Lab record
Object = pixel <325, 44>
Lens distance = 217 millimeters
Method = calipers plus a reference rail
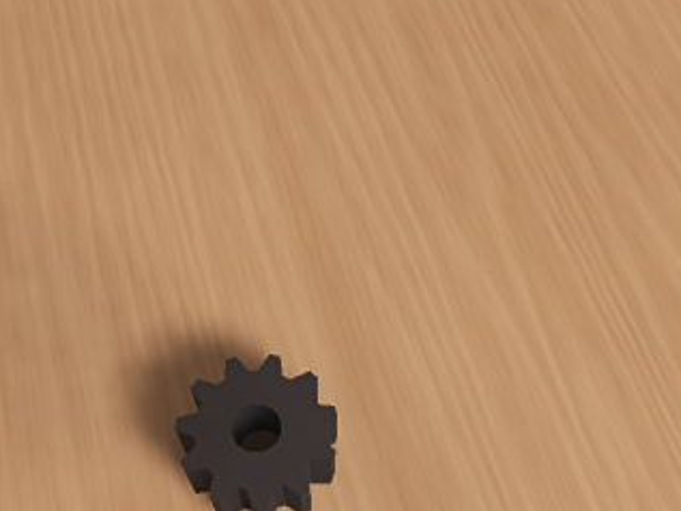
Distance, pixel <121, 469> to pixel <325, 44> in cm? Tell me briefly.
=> From pixel <121, 469> to pixel <325, 44> it is 11.2cm.
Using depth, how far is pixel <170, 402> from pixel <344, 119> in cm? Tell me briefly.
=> Measured in 3D, the distance from pixel <170, 402> to pixel <344, 119> is 7.7cm.
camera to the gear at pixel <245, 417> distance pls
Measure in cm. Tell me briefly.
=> The camera sees the gear at pixel <245, 417> at a depth of 15.9cm.
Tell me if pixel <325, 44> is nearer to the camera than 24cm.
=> yes
